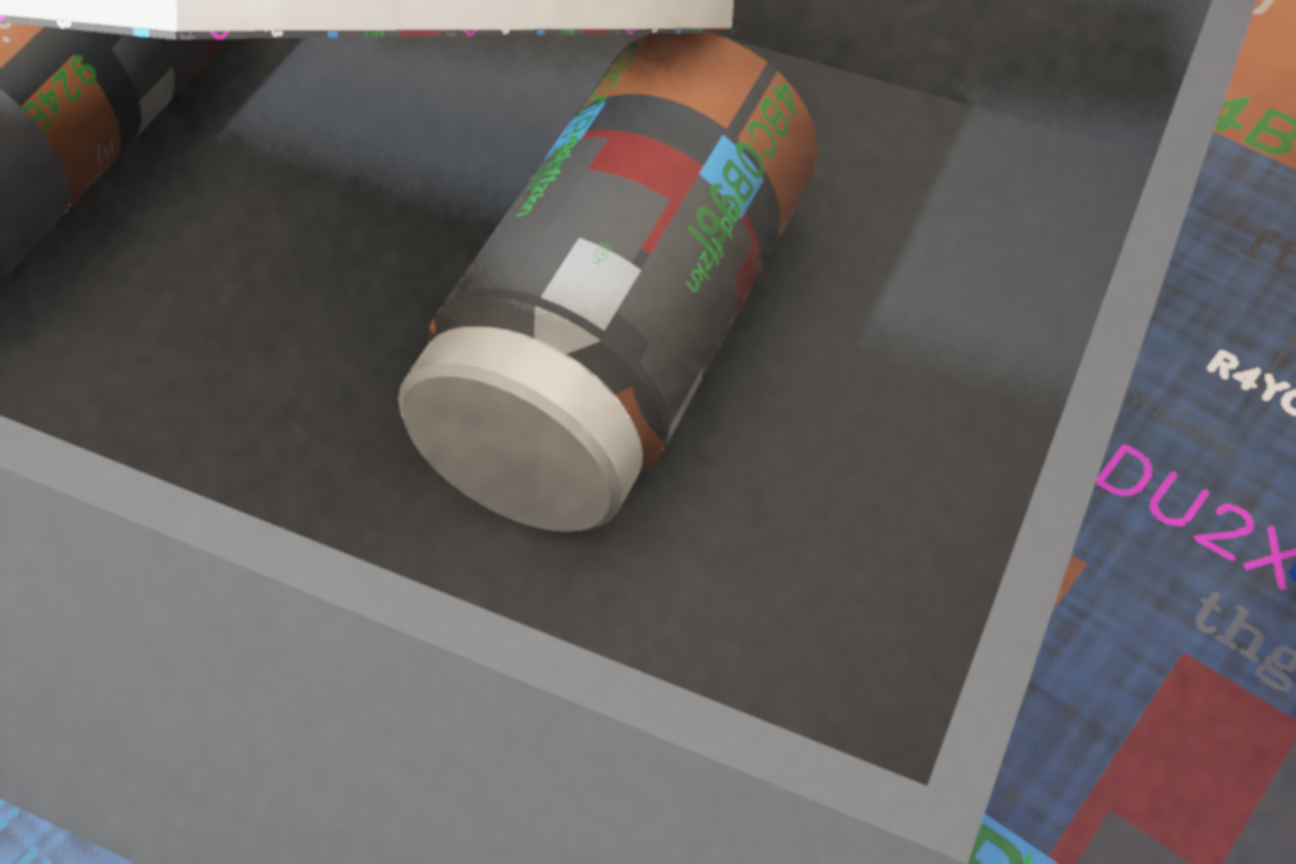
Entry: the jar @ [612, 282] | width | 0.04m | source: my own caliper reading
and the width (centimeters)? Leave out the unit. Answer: 4
